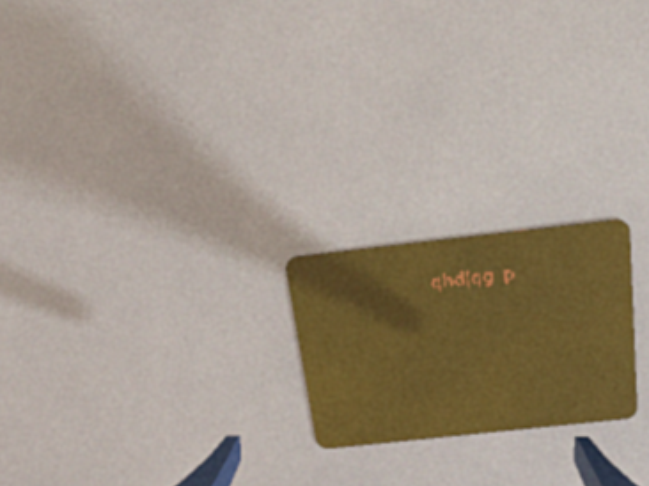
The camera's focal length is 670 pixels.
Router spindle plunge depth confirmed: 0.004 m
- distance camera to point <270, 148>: 0.16 m
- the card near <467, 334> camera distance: 0.17 m
